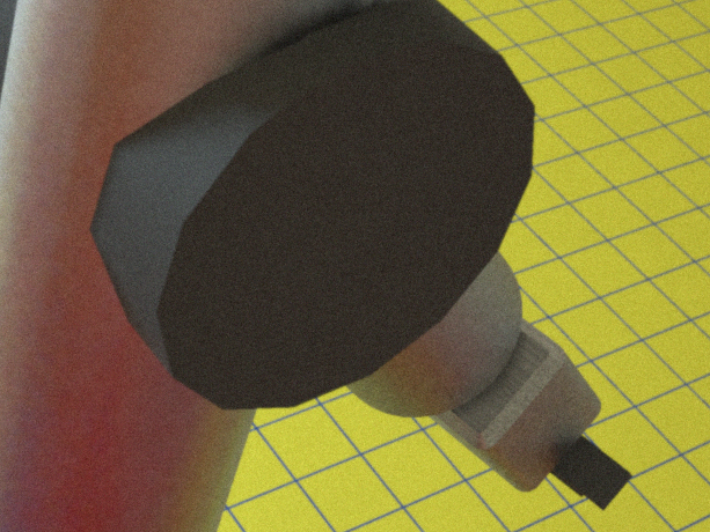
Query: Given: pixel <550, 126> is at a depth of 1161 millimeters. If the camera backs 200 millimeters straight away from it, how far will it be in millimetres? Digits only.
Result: 1361
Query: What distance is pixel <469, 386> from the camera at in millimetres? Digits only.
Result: 408
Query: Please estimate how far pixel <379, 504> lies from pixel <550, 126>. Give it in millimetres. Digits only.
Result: 406
